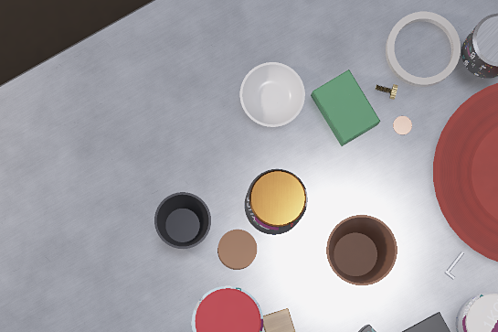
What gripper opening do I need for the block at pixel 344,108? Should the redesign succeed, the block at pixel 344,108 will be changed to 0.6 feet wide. 0.2 feet
